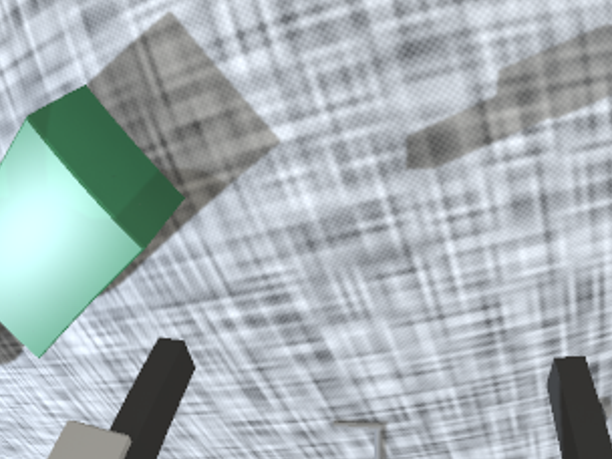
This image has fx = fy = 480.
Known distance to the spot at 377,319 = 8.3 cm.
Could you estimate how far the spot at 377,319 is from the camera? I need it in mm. 83 millimeters
